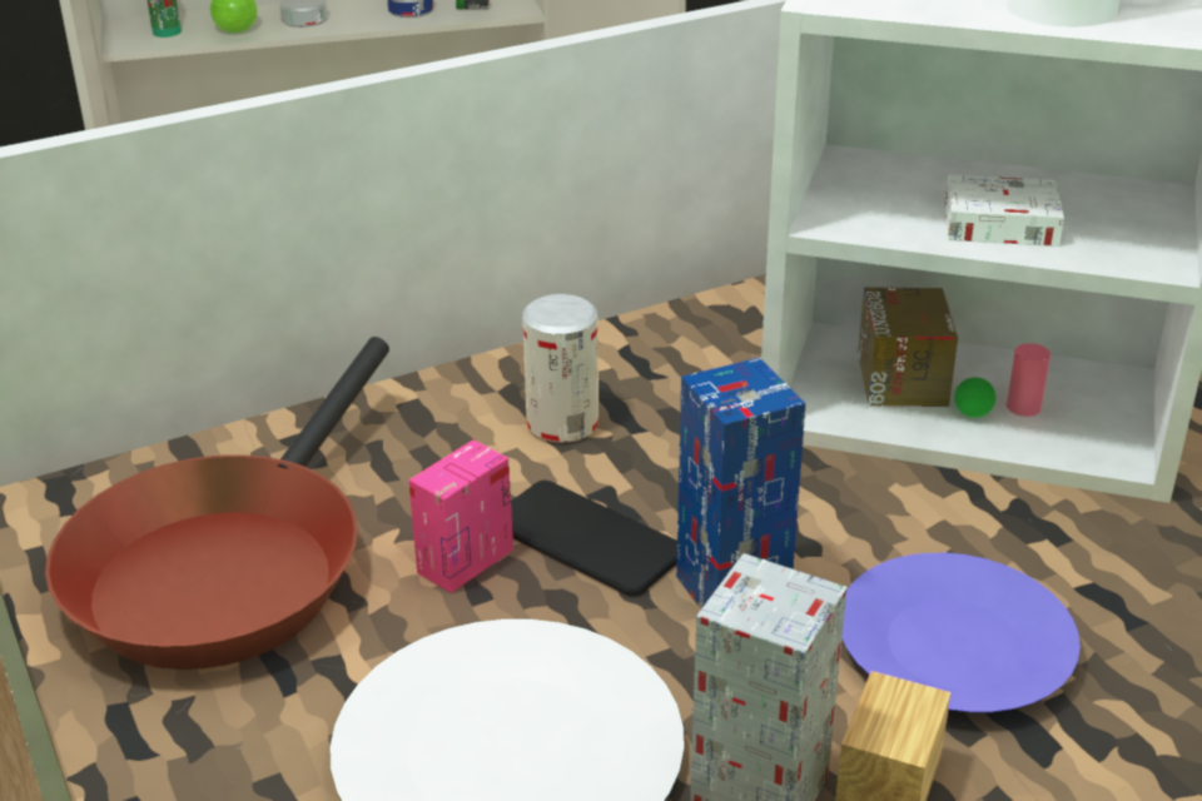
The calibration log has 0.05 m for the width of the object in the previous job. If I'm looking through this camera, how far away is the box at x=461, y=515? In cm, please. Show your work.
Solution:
Physical size ≈ 8.1 cm
Edge pixels: (412, 521), (509, 512)
Size in the image = √((509 − 412)² + (521 − 512)²) = 97 px
Focal length ≈ 1590 px
Depth = focal length × physical size ÷ size in the image = 1590 × 8.1 ÷ 97 = 132.8 cm
